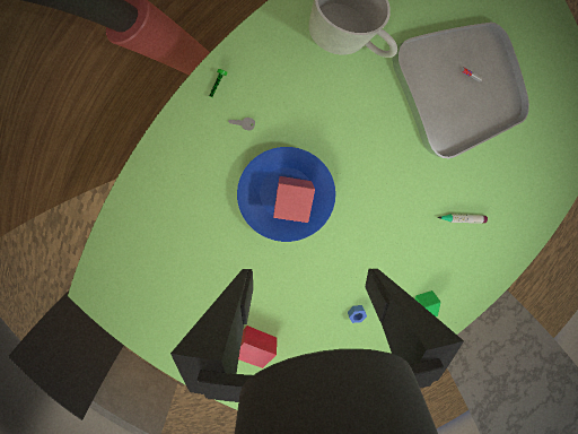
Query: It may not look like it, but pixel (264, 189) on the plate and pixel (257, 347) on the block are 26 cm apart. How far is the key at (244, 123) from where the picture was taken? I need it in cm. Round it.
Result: 29 cm.
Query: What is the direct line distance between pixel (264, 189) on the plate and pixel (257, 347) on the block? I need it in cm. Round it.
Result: 26 cm.
